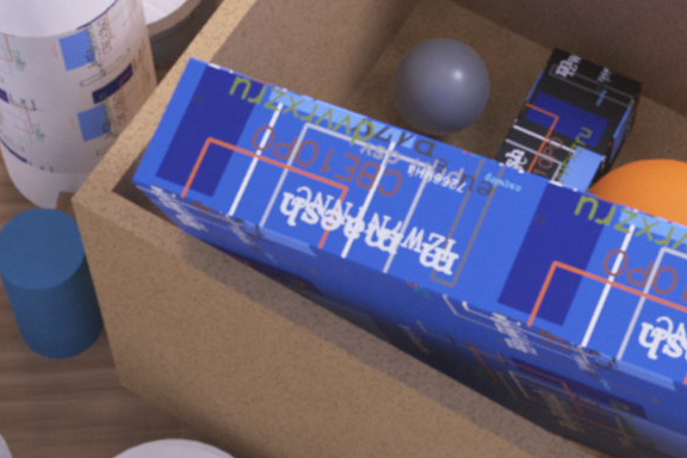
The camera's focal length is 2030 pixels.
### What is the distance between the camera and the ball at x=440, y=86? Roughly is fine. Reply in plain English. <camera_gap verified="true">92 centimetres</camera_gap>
92 centimetres.

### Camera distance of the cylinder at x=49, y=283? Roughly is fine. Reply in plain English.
Depth: 85 centimetres.

